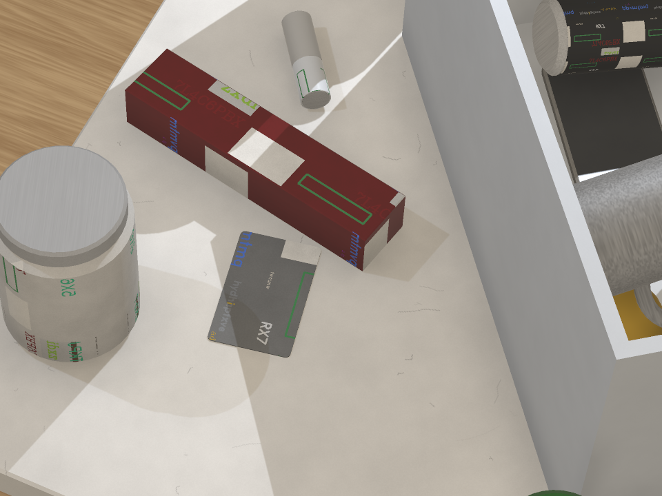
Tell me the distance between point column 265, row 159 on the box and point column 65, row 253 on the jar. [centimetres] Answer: 19
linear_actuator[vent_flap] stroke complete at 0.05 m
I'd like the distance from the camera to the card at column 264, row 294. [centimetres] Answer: 149
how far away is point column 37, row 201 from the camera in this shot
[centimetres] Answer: 138
